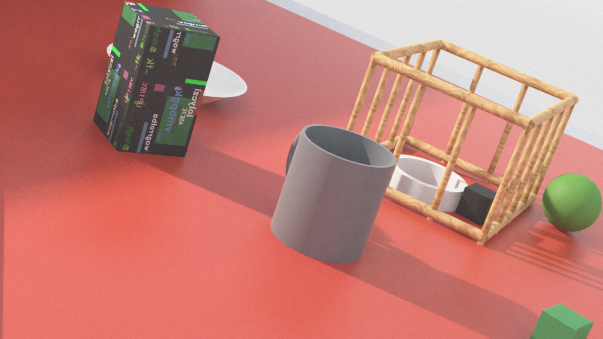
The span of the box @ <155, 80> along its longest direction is 6 inches.
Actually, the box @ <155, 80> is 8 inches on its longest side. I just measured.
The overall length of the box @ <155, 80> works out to 8 inches.
